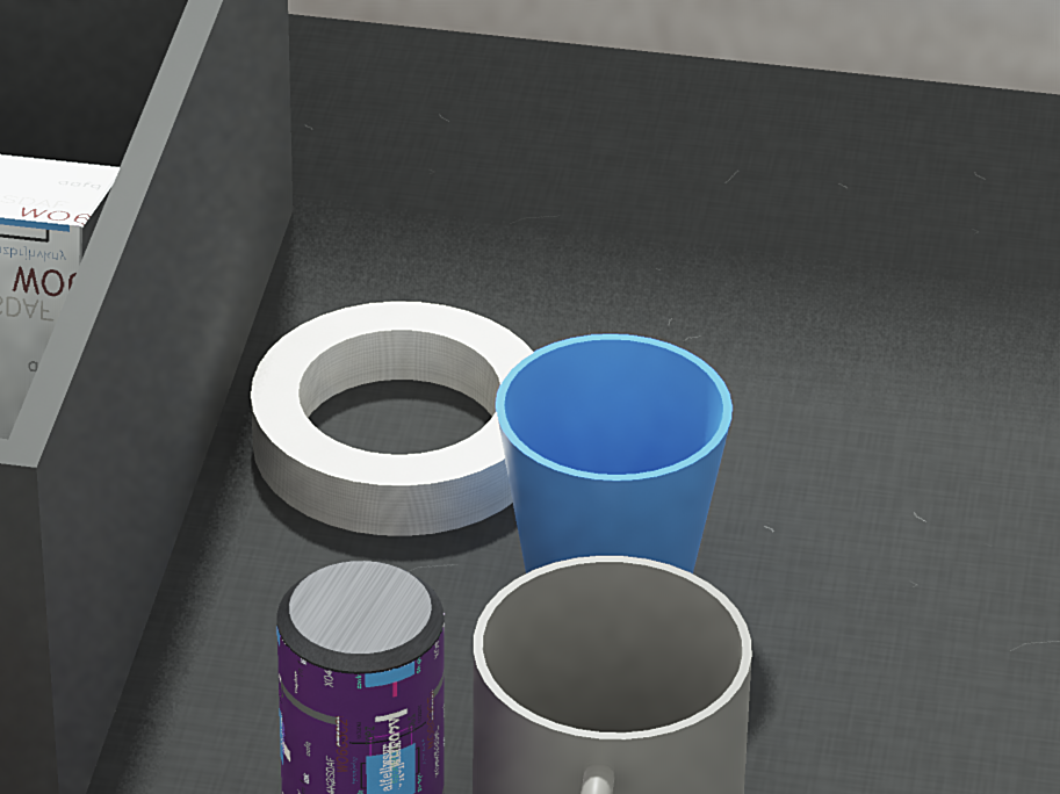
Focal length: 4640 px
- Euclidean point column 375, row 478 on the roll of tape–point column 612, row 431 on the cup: 0.09 m
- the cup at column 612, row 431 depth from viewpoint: 1.68 m
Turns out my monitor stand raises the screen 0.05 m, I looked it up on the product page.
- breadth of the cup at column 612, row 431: 0.08 m
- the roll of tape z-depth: 1.69 m
